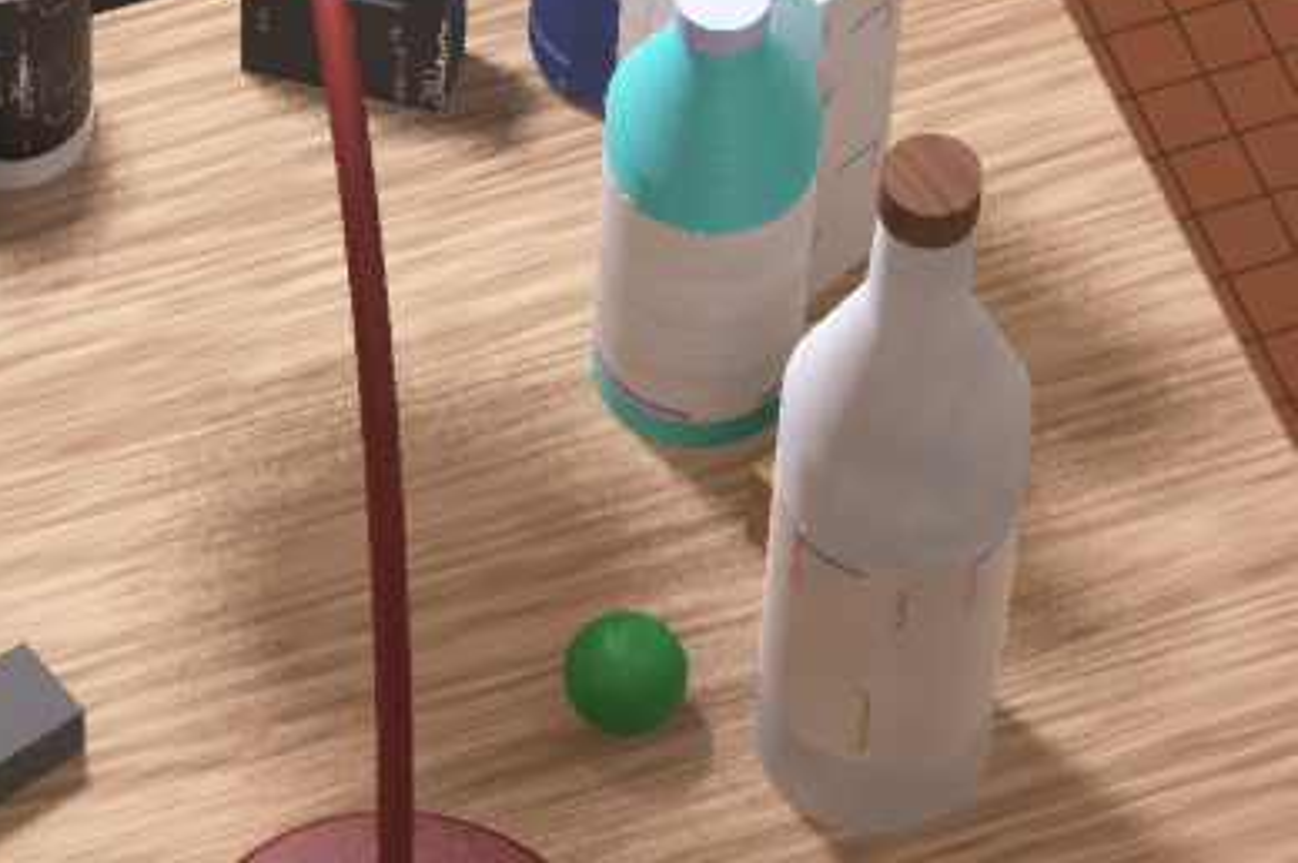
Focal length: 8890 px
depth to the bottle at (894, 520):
2.67 m
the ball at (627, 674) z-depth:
2.81 m
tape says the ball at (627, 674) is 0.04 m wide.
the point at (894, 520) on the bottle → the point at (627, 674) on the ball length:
0.17 m
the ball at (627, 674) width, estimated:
0.04 m
